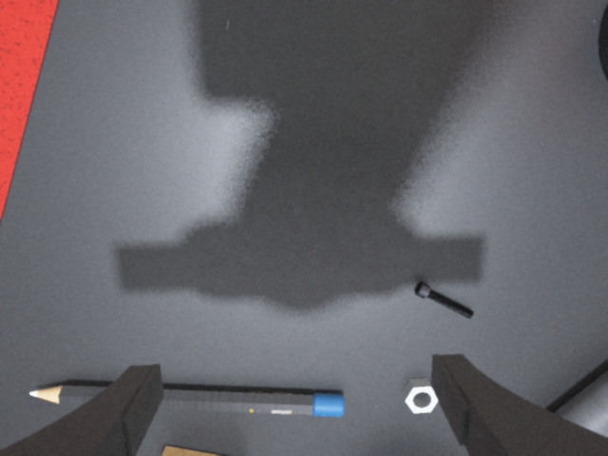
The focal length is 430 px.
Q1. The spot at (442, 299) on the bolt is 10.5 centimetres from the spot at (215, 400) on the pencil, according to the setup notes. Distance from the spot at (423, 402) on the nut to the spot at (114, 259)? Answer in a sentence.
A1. I get 14.6 centimetres.

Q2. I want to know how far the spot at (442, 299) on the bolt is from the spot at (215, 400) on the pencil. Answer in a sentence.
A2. The stated value is 10.5 centimetres.

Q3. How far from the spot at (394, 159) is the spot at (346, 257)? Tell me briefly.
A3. Straight line: 4.4 centimetres.

